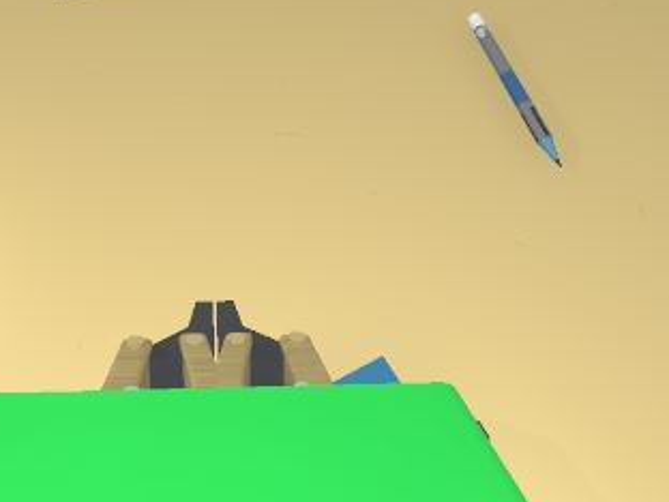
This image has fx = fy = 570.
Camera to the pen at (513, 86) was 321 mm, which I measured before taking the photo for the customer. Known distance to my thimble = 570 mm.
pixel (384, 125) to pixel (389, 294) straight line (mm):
97
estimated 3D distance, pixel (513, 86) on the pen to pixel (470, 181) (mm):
64
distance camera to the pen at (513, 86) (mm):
321
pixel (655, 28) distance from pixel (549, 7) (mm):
55
